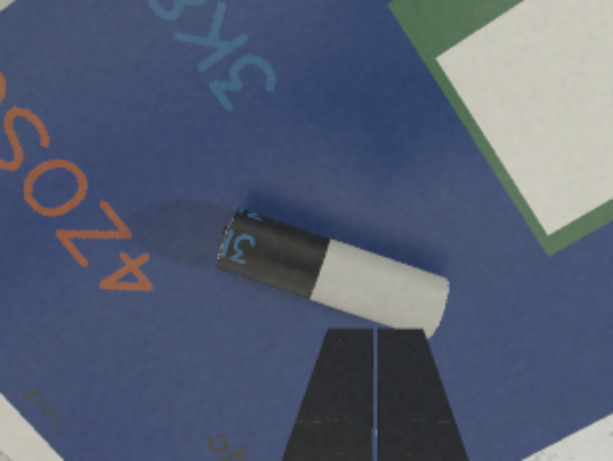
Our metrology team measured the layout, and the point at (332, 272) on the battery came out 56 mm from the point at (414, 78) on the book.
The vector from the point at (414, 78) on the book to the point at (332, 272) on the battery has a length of 56 mm.
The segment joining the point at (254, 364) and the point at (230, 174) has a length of 61 mm.
